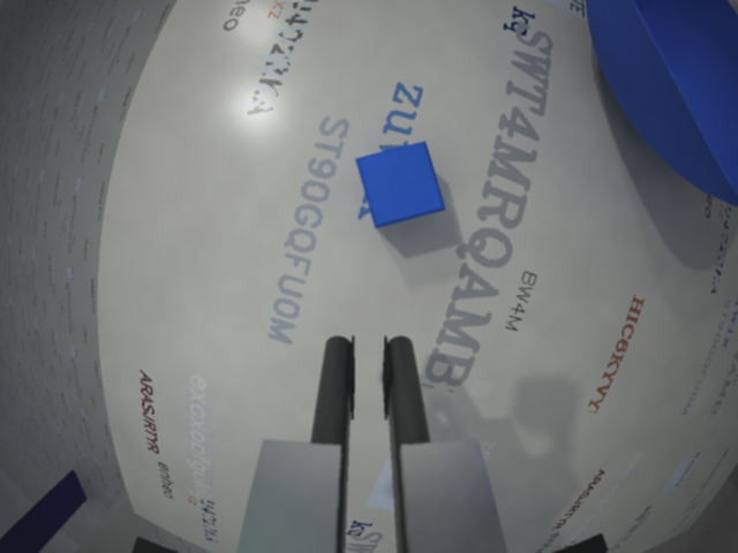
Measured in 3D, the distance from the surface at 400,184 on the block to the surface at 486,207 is 2.2 inches.
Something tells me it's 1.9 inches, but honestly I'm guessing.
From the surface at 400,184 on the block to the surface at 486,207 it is 2.2 inches.
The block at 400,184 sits 4.8 inches from the camera.
